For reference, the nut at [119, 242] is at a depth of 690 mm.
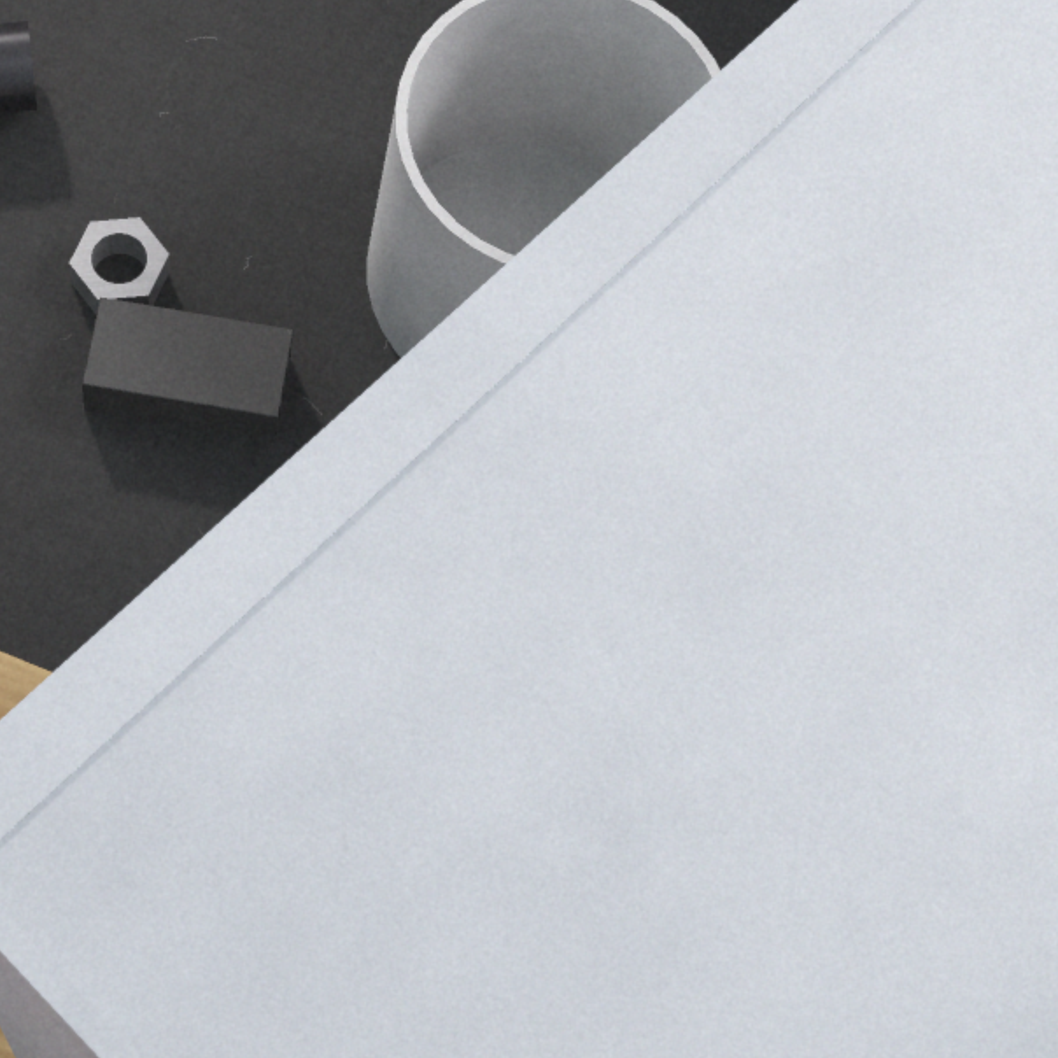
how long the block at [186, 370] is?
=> It's 57 mm long.
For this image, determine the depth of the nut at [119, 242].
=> That's given as 690 mm.
